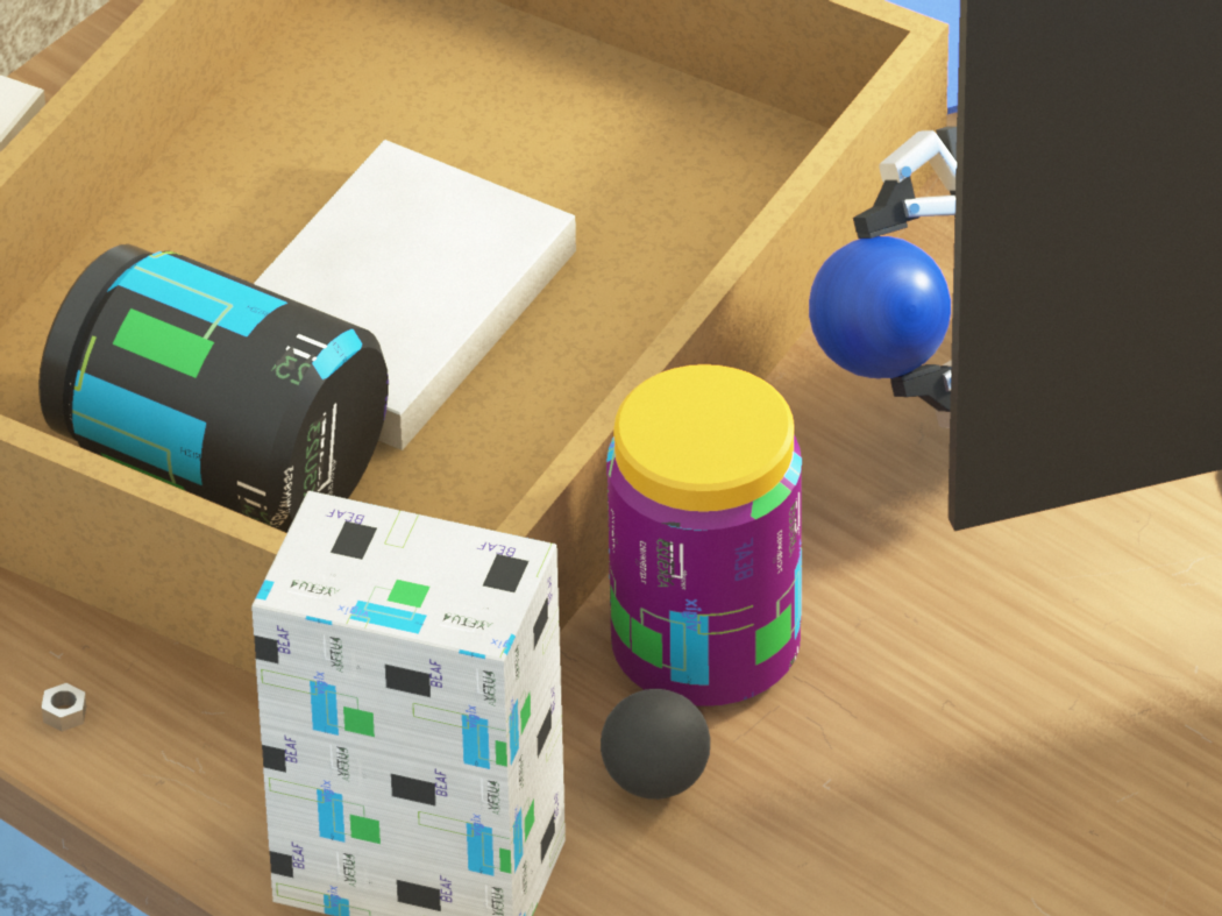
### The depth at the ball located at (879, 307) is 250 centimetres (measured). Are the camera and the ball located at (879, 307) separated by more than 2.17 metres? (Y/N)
Y

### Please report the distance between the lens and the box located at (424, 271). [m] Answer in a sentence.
The z-distance from the camera to the box located at (424, 271) is 2.62 metres.

